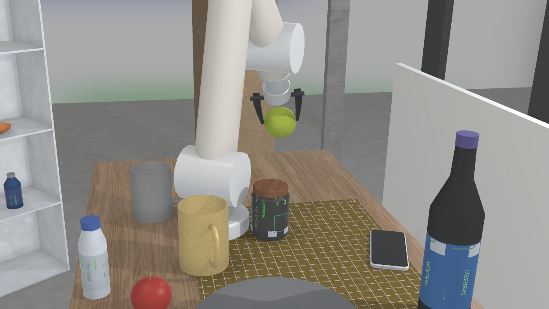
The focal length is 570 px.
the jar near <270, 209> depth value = 1080 millimeters
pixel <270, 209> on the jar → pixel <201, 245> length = 171 millimeters
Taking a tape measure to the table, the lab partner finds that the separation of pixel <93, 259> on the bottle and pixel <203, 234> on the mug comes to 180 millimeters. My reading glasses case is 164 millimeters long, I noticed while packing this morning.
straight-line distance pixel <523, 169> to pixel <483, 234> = 207 millimeters
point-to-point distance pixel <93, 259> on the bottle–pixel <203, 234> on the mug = 180 millimeters
